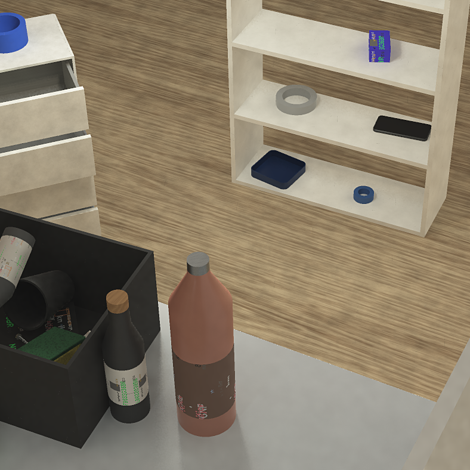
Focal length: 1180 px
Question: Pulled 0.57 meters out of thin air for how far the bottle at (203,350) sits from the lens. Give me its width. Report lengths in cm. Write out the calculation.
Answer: Depth ≈ 163.4 cm
Endpoints: (171, 345), (233, 343)
Size in the image = sqrt((233 - 171)^2 + (345 - 343)^2) = 62 px
Real size = depth * size in the image / focal length = 163.4 * 62 / 1180 = 8.6 cm
